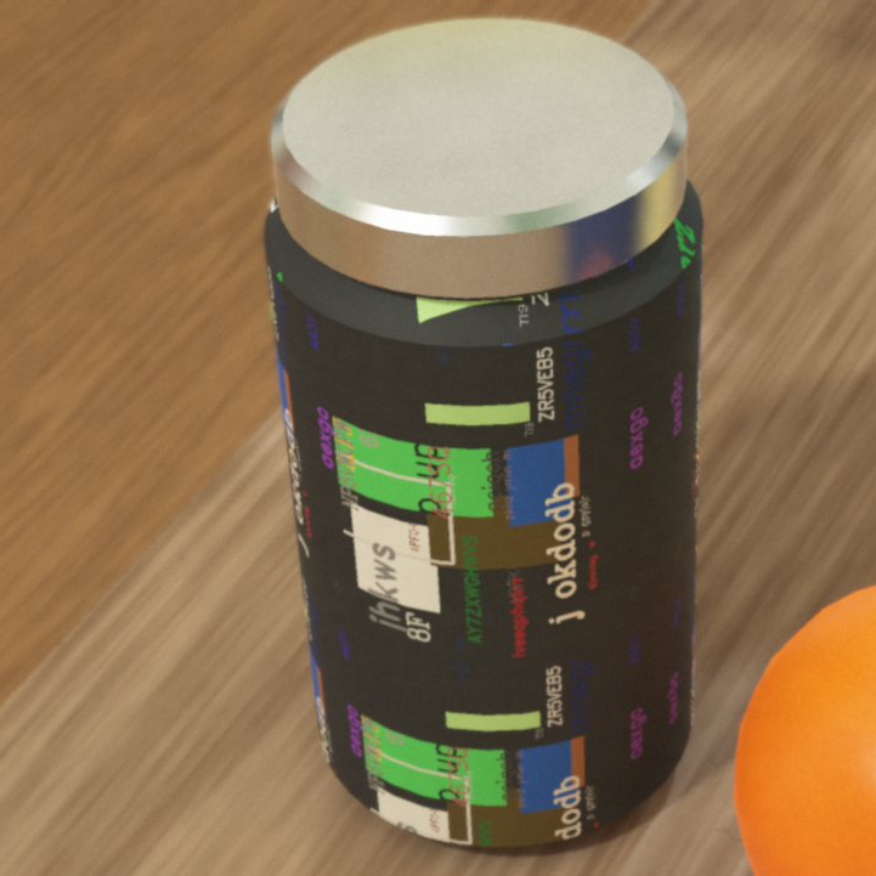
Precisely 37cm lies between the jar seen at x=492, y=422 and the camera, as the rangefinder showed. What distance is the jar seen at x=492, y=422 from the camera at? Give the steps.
Depth ≈ 37.0 cm (from the question)
Answer: 37.0 cm
